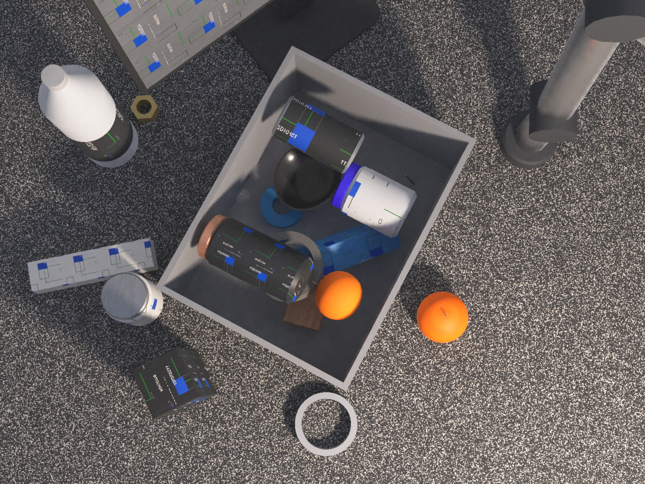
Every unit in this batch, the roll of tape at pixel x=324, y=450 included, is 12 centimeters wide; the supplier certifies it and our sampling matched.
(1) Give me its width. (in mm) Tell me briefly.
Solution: 120 millimetres wide.
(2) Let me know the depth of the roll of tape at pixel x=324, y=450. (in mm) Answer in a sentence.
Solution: The depth is 1680 millimetres.
